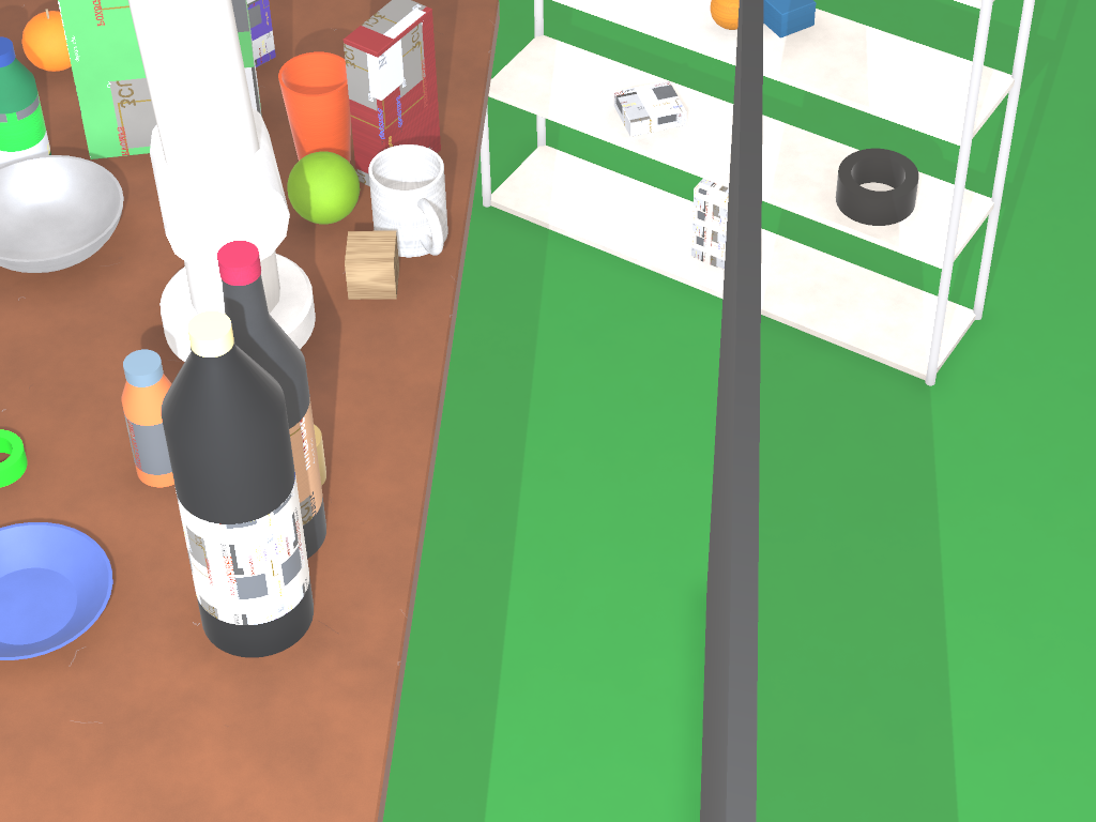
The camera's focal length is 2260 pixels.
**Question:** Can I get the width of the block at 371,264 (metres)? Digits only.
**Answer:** 0.05

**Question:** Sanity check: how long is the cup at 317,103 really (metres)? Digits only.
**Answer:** 0.09

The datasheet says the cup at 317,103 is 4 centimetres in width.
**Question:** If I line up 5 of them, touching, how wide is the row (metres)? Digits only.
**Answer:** 0.2

